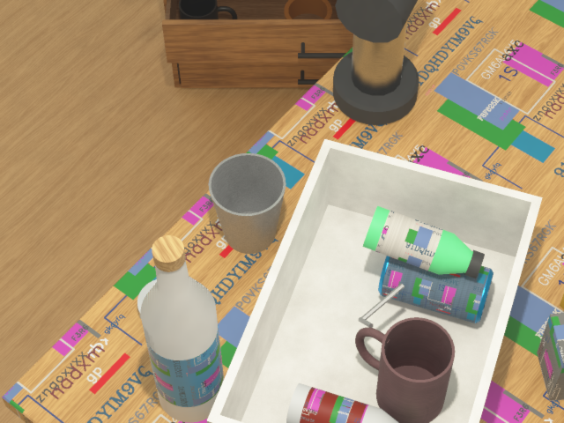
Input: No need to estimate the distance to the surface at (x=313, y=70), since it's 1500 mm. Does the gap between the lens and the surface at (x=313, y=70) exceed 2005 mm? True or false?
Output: false
